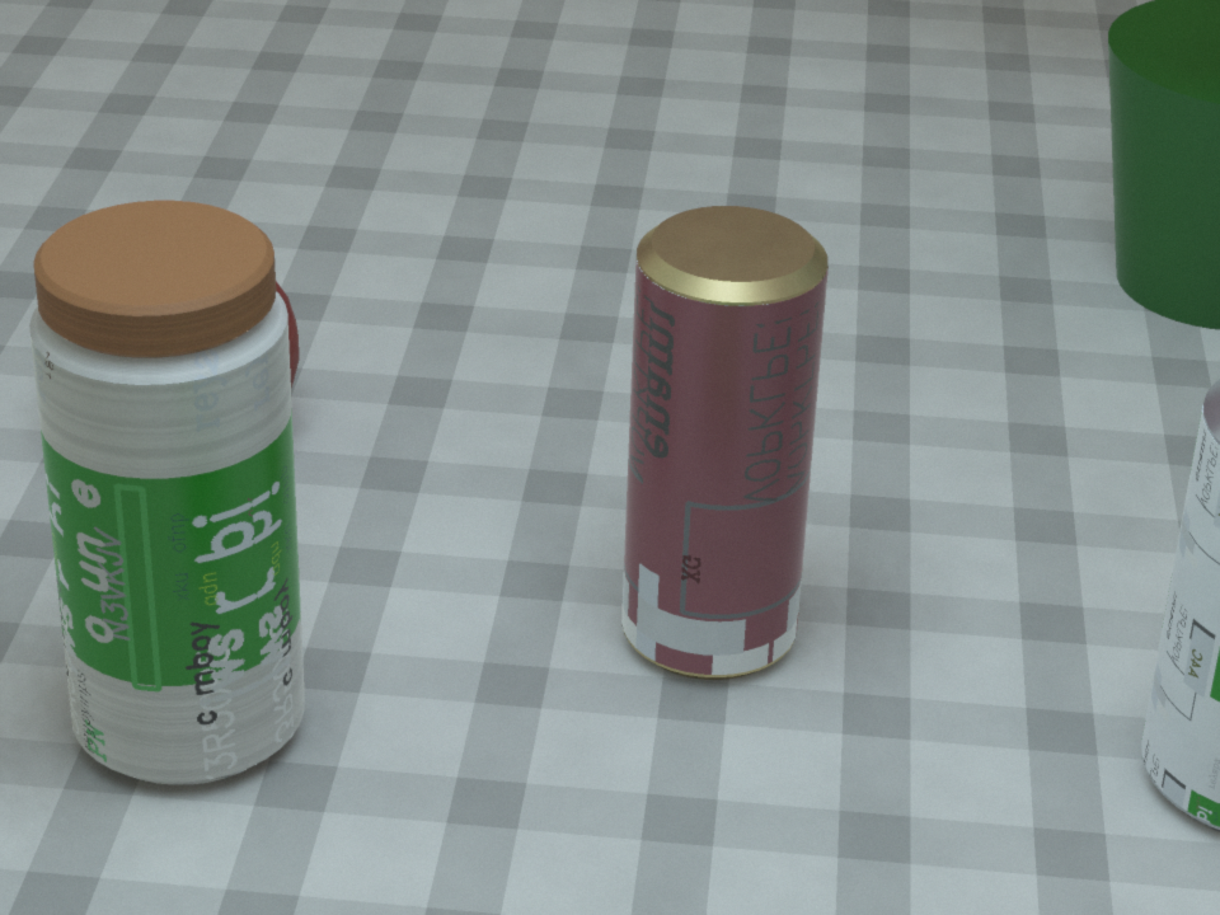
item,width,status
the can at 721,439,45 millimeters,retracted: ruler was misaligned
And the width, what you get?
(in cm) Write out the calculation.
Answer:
Distance ≈ 72.1 cm
Opposite edges: (630, 439), (812, 446)
Size in the image = √((812 − 630)² + (446 − 439)²) = 182 px
Focal length ≈ 2550 px
Actual size = distance × size in the image / focal length = 72.1 × 182 / 2550 = 5.1 cm
